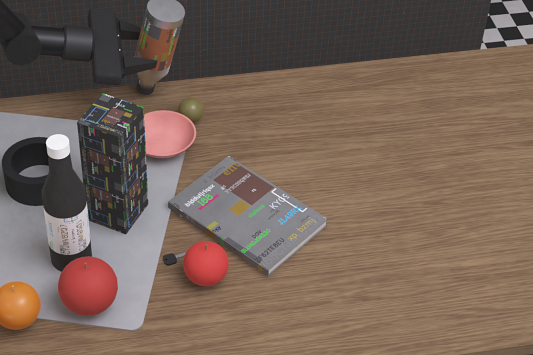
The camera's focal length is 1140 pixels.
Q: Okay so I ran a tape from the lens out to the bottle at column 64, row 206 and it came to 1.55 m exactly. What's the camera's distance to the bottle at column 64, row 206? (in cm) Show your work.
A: Depth ≈ 155.0 cm, as given
So the depth is 155.0 cm.
